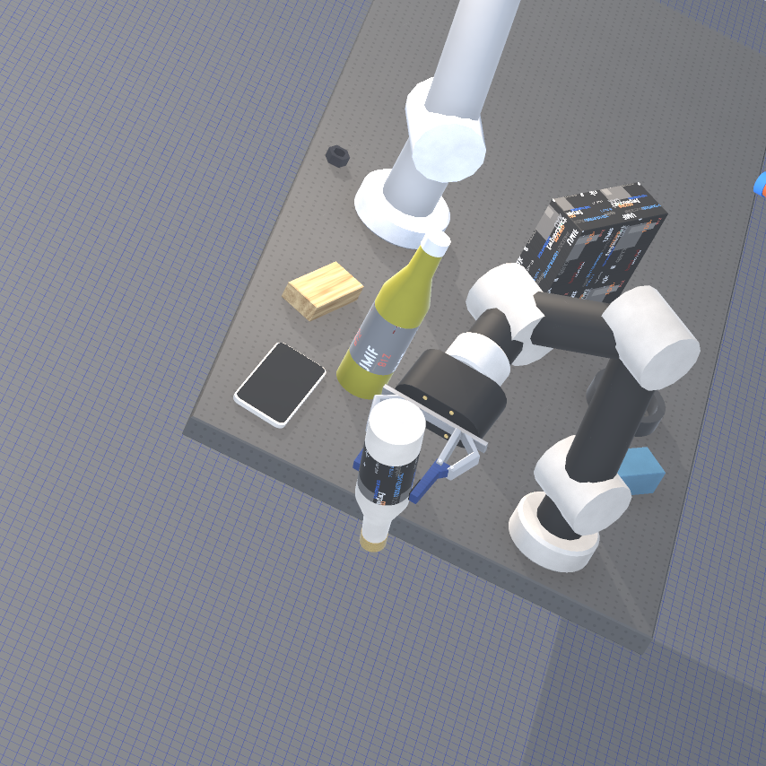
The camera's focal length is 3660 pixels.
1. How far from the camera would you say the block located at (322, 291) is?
14.4 feet
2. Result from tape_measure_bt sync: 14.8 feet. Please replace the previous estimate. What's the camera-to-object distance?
14.8 feet
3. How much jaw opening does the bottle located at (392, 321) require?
0.2 feet
